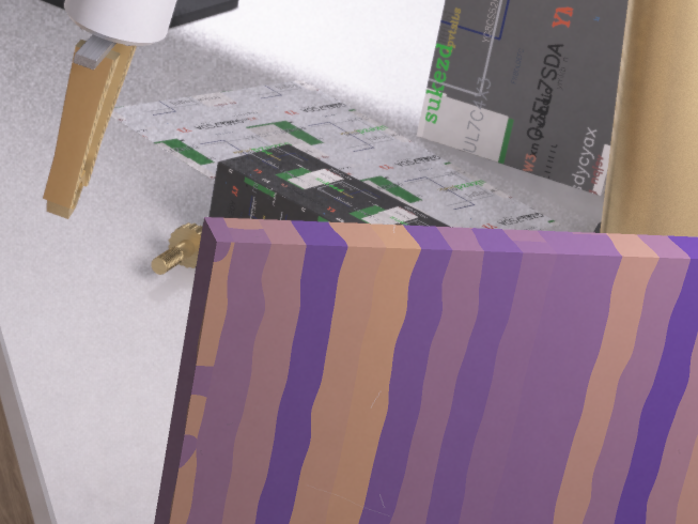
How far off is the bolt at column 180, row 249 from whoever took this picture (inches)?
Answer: 50.2 inches
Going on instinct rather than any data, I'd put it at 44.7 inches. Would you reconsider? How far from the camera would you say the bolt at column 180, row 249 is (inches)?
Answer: 50.2 inches
